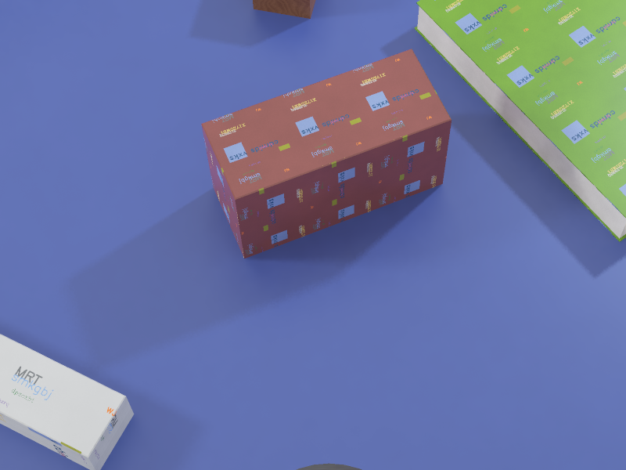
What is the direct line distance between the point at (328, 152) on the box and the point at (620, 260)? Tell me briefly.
Estimated: 23.7 cm.
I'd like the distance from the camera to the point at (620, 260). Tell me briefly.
About 91.1 cm from the camera.
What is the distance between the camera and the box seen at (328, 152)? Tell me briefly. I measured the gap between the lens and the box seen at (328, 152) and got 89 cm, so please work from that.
89 cm.
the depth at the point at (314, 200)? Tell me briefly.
That's 92.2 cm.
